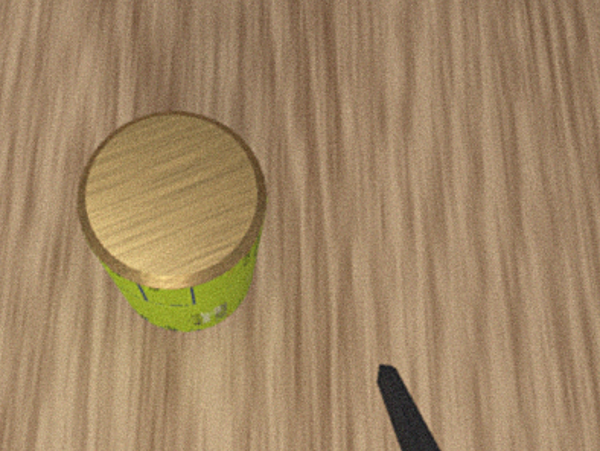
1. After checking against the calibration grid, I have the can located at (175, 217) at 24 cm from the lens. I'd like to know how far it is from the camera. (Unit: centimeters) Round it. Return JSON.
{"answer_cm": 24}
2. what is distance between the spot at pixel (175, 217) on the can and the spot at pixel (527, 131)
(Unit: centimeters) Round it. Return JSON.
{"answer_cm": 25}
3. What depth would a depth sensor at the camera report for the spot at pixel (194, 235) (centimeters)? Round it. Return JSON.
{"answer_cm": 24}
